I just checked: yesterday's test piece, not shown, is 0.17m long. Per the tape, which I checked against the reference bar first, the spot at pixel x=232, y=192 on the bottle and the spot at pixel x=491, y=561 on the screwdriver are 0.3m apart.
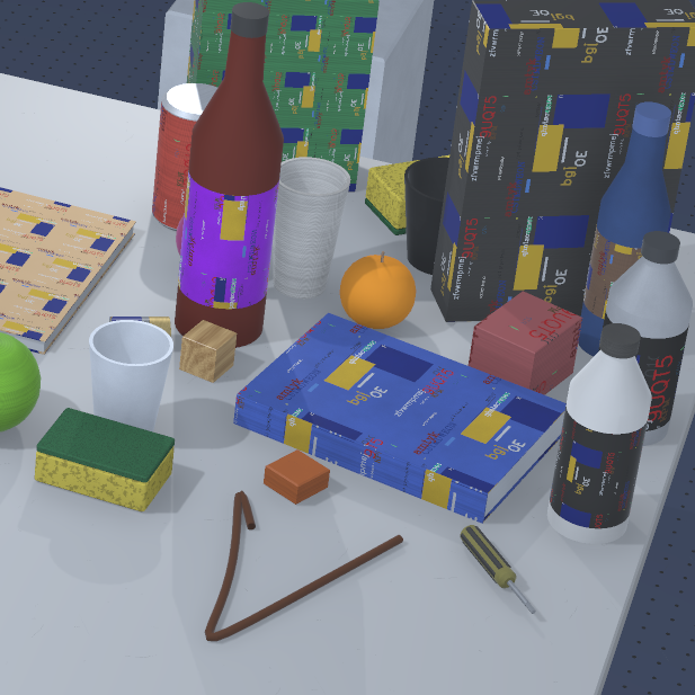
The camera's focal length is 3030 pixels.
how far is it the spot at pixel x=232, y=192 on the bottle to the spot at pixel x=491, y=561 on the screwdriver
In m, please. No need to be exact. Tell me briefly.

0.3m

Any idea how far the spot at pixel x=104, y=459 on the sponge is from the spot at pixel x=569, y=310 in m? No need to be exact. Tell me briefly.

Straight line: 0.4m.

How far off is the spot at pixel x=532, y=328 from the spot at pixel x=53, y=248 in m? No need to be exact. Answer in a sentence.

It comes to 0.3m.

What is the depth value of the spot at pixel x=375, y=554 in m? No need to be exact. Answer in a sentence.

The depth is 1.8m.

